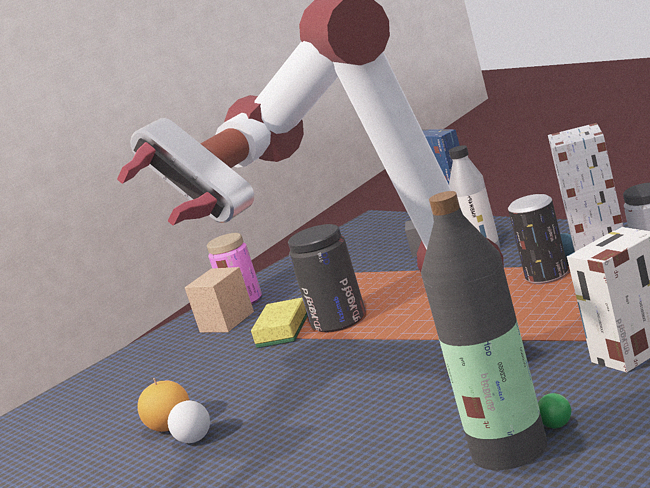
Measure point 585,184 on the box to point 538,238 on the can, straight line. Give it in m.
Approximately 0.1 m.
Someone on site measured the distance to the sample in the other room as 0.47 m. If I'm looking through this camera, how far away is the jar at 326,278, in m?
Approximately 1.8 m.
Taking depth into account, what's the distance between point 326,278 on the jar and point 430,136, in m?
Approximately 0.4 m.
